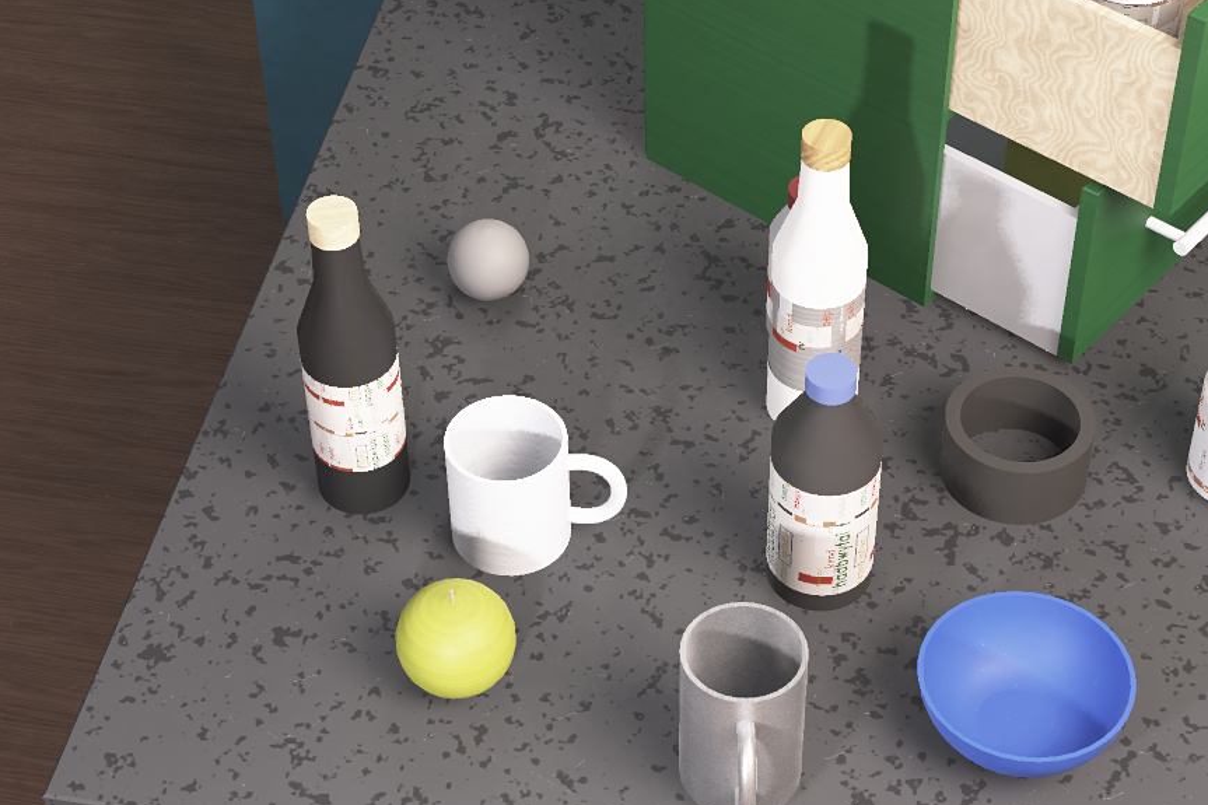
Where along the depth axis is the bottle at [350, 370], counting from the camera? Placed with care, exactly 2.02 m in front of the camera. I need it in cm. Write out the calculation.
Distance = 202.0 cm (as stated)
Answer: 202.0 cm
